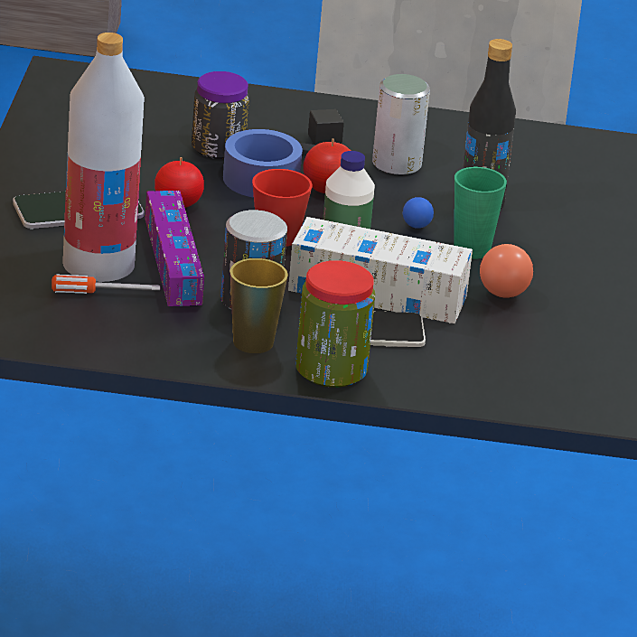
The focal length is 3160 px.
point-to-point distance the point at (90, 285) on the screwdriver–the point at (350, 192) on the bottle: 0.34 metres.
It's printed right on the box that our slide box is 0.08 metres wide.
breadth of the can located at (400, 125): 0.06 metres.
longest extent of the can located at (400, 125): 0.14 metres.
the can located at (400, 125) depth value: 4.14 metres.
